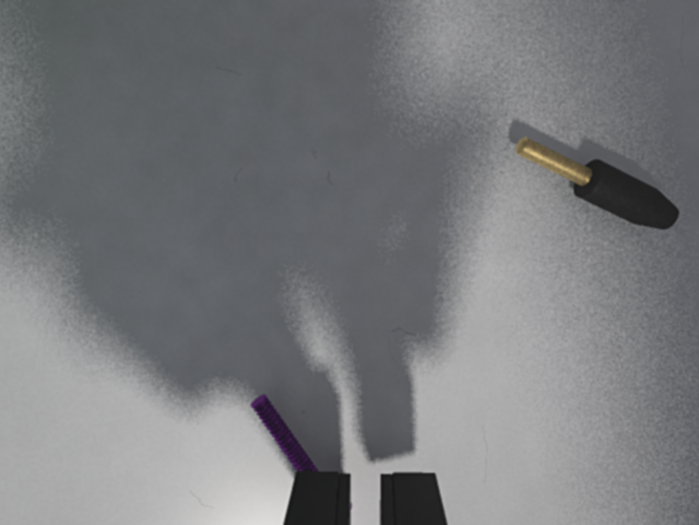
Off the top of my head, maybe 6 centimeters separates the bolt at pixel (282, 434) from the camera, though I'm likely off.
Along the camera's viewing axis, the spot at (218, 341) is 11 centimeters out.
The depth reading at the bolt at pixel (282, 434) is 11 centimeters.
